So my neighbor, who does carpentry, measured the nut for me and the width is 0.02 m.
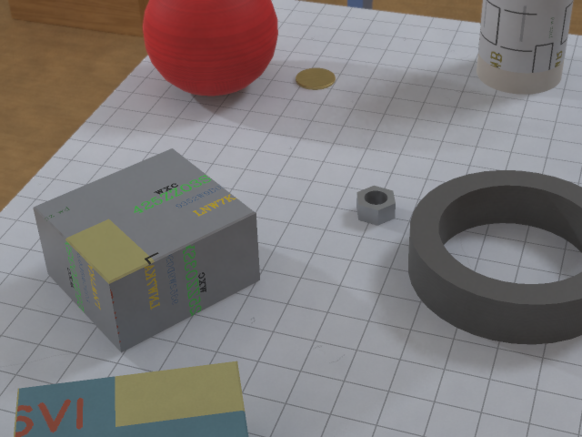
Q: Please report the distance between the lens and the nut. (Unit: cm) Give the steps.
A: Physical size = 2.0 cm (your figure)
Endpoints: (356, 205), (395, 205)
Apparent size = 395 − 356 = 39 px
Focal length ≈ 1020 px
Distance from the camera = focal length × physical size / apparent size = 1020 × 2.0 / 39 = 52.3 cm
